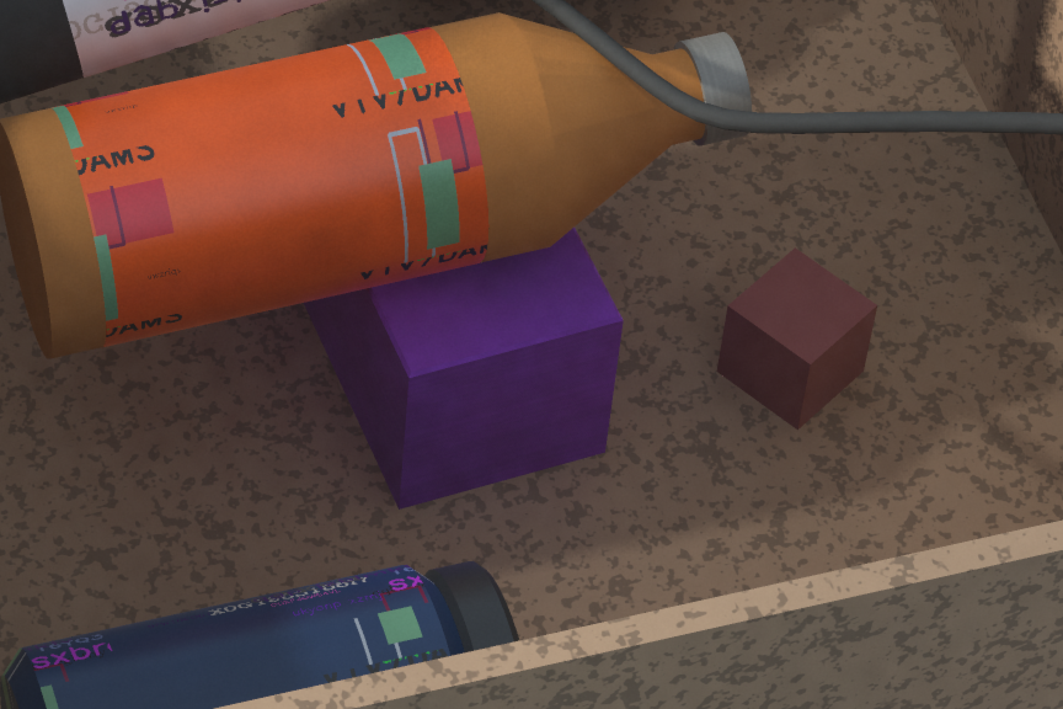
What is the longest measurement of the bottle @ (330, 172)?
It measures roughly 0.183 m.
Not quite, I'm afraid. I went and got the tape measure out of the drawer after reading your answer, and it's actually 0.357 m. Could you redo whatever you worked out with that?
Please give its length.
It's 0.357 m long.
